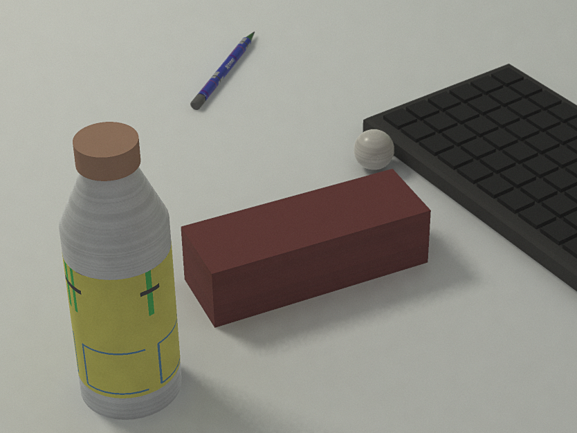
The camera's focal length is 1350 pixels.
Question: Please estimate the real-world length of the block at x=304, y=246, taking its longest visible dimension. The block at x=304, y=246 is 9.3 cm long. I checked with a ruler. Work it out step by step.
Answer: Actual size = 9.3 cm (your figure)
Answer: 9.3 cm
